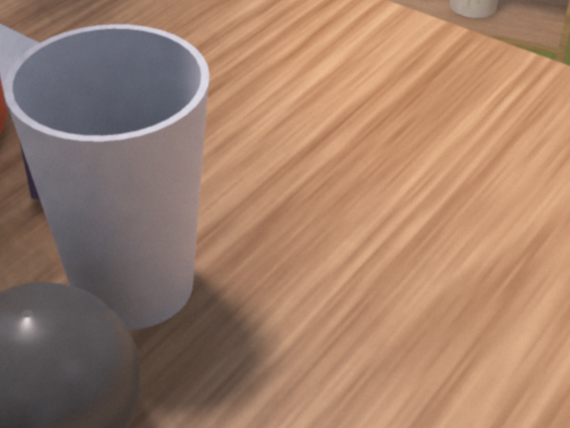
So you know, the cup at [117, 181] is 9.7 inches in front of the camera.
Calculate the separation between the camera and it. The camera is 9.7 inches from the cup at [117, 181].
